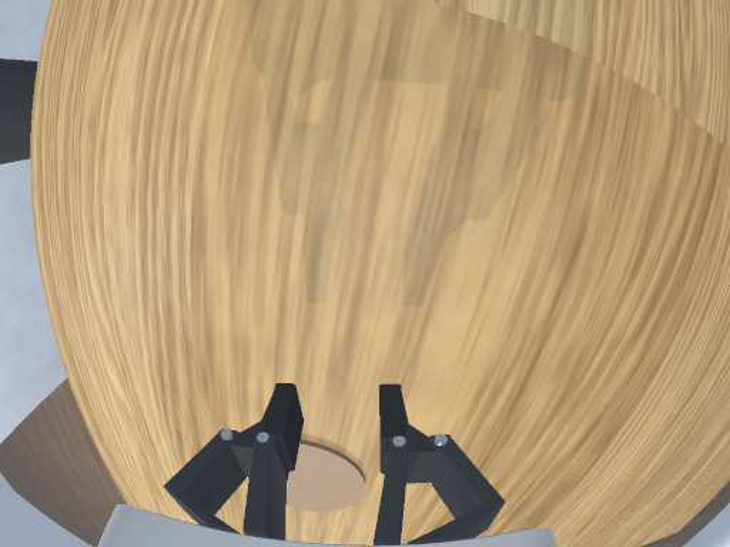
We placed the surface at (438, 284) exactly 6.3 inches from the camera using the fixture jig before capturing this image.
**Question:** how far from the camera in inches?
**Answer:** 6.3 inches.

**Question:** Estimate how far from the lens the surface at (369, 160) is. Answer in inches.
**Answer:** About 5.6 inches.

